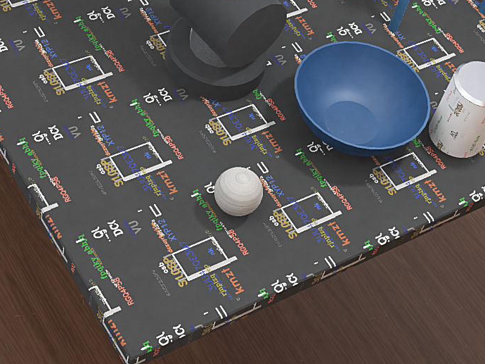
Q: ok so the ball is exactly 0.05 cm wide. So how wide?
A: Roughly 0.05 m. The 0.05 cm figure must have the wrong number or unit.
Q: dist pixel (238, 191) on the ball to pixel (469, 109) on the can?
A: 0.31 m.
